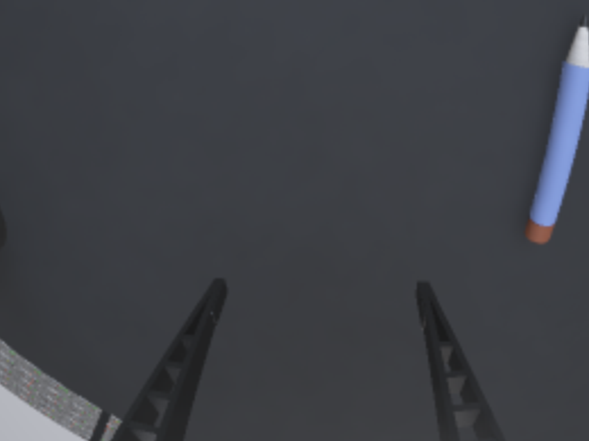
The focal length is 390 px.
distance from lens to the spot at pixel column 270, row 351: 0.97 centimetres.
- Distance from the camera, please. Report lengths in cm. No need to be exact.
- Roughly 32 centimetres. The 0.97 centimetres figure must have the wrong number or unit.
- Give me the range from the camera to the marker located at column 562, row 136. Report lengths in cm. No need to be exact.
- 17 centimetres
